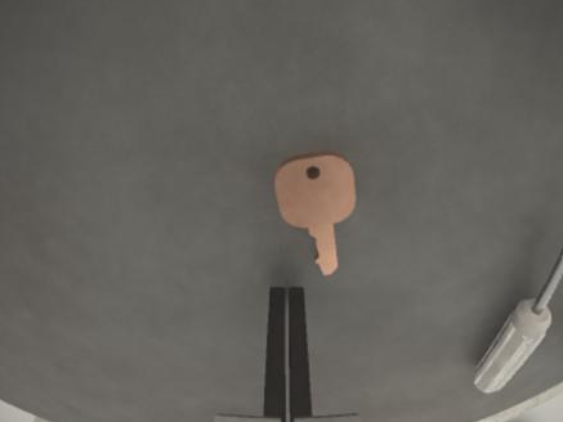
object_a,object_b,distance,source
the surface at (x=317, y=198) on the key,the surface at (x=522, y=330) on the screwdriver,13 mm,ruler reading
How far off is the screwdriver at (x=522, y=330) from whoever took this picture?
Around 11.1 centimetres.

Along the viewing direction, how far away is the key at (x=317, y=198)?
Around 8.7 centimetres.

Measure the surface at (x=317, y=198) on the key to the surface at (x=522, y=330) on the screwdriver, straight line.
I think there's been a mix-up: it looks like 13 centimetres, not 13 mm.

